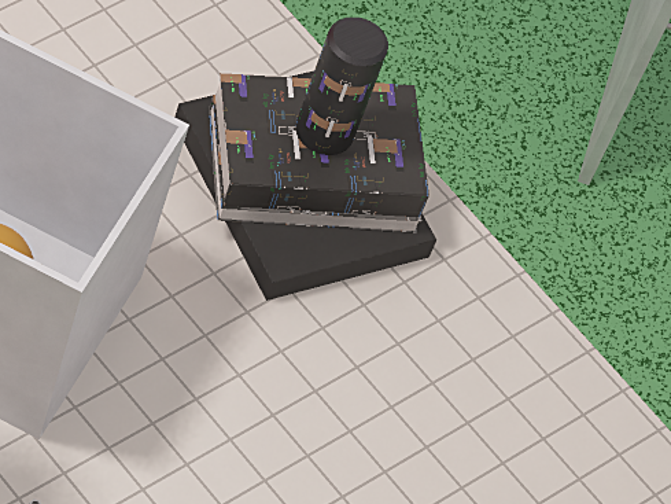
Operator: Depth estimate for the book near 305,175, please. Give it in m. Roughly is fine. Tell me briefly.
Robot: Maybe 2.9 meters.
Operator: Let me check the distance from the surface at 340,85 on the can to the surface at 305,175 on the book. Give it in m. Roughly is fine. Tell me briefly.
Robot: roughly 0.1 meters
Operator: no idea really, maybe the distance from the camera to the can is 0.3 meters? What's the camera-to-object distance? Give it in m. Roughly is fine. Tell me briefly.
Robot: Roughly 2.9 meters from the viewpoint.
